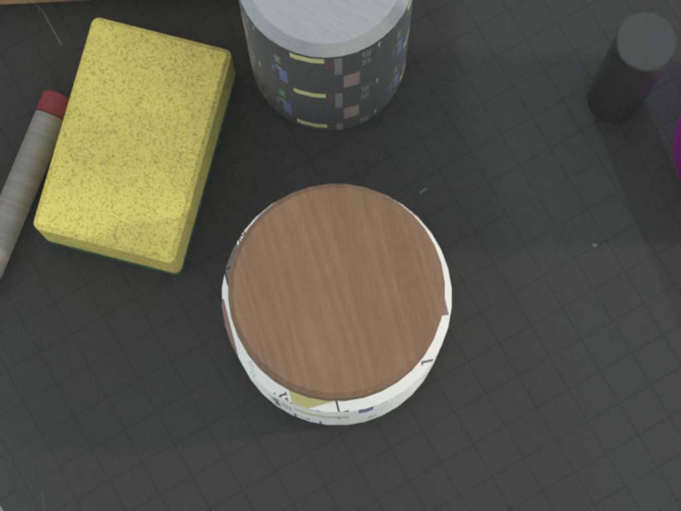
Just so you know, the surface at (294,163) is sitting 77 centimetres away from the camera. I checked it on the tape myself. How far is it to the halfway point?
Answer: 38.5 centimetres.
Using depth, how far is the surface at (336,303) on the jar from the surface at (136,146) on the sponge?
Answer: 12.4 centimetres.
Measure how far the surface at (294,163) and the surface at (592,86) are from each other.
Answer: 13 centimetres.
